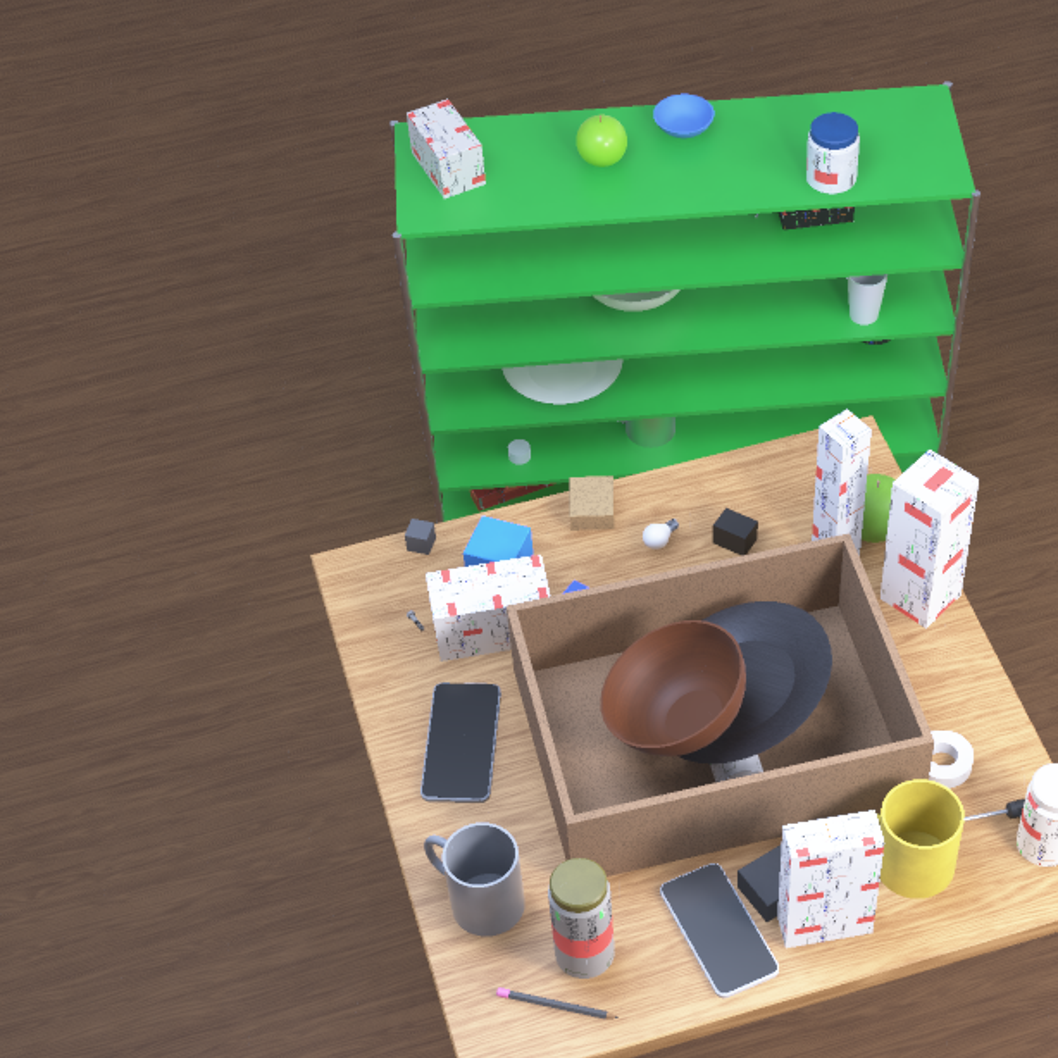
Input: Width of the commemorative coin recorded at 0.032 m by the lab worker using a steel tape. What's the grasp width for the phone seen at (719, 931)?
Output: About 0.07 m.
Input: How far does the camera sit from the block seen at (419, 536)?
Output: 2.54 m from the camera.
